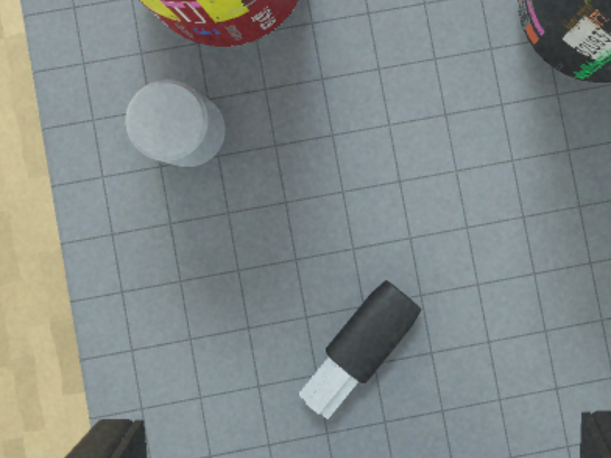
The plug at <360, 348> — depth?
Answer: 9.2 in
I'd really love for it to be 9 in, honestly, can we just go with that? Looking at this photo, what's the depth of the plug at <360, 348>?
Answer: 9.2 in
